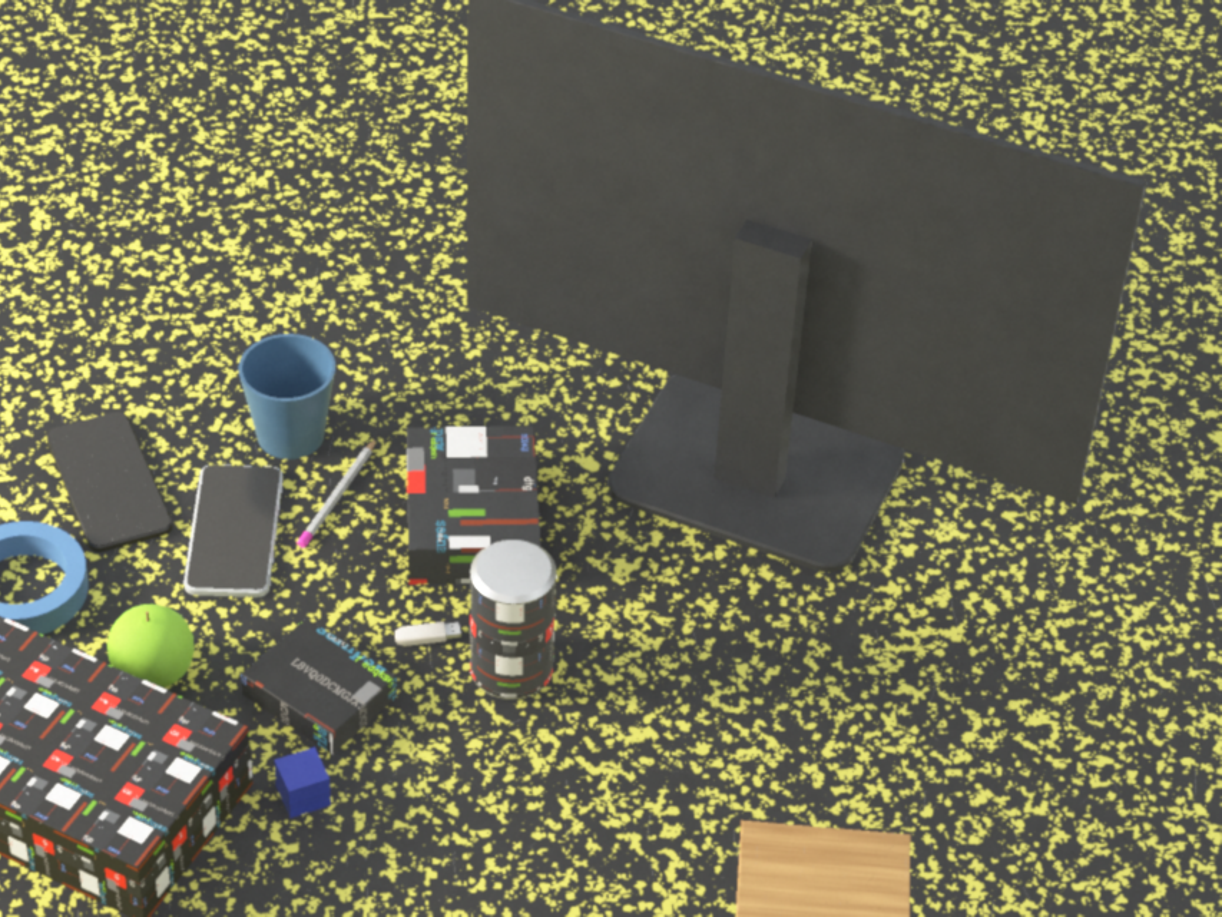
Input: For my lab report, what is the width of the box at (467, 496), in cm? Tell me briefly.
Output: I'd put it at 11 cm.
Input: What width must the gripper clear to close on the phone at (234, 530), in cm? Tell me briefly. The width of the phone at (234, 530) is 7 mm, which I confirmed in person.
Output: About 7 cm, going by the photo. Is 7 mm a typo?
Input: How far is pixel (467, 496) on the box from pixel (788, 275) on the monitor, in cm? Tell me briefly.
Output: roughly 33 cm
